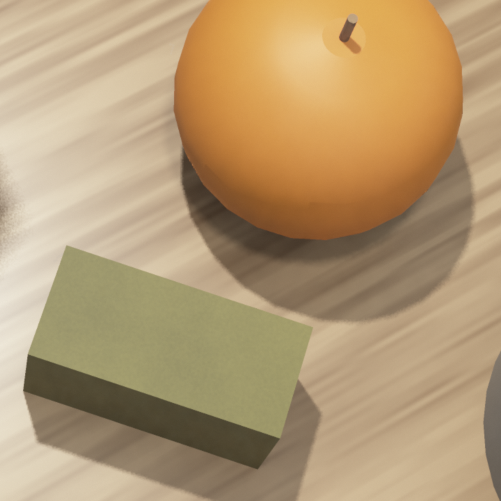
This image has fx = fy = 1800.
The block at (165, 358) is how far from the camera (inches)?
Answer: Somewhere near 17.1 inches.
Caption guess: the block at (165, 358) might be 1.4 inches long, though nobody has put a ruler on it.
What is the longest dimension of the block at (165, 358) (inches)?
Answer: around 2.5 inches
